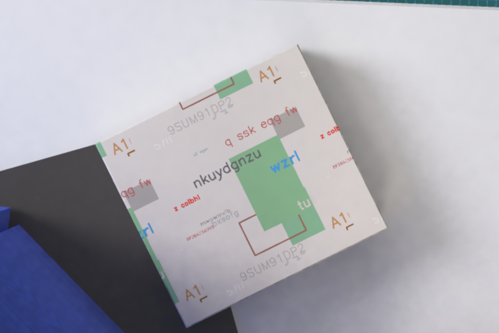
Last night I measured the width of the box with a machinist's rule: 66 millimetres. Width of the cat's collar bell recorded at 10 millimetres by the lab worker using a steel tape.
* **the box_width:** 66 millimetres
